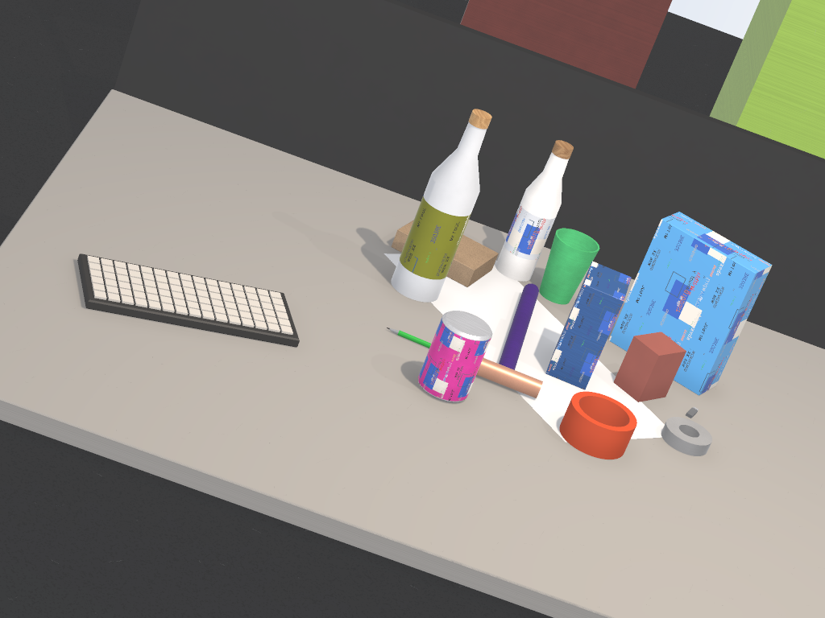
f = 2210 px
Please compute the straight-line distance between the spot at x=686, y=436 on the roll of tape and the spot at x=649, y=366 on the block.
0.13 m
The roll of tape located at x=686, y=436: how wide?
0.07 m
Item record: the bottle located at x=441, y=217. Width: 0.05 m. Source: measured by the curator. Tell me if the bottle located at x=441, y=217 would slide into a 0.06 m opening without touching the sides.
yes
